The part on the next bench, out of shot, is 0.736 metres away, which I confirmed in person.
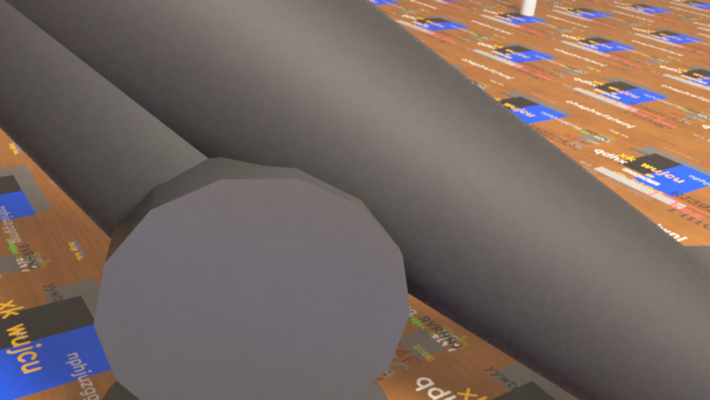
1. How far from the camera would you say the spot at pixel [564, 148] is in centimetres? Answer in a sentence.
Seen from the camera, the spot at pixel [564, 148] lies at a depth of 80 cm.
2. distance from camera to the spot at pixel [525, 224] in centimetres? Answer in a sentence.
The z-distance from the camera to the spot at pixel [525, 224] is 25.7 cm.
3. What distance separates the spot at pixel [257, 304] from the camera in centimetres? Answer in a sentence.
The depth of the spot at pixel [257, 304] is 25 cm.
